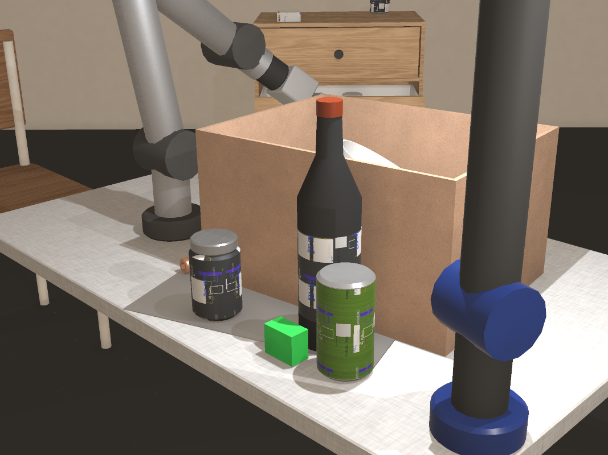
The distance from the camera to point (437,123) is 47 inches.
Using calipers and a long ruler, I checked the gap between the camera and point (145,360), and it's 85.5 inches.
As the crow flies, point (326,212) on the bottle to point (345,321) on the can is 4.9 inches.
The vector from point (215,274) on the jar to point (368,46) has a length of 60.3 inches.
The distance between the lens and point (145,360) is 85.5 inches.
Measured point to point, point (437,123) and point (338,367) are 18.5 inches apart.
